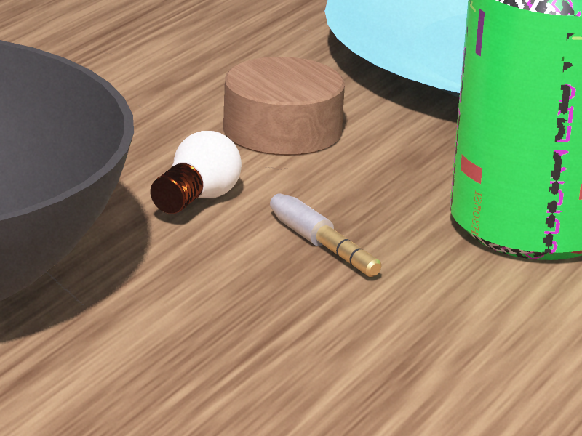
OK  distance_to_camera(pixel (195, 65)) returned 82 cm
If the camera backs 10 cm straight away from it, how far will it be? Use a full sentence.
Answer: It works out to 92 cm.
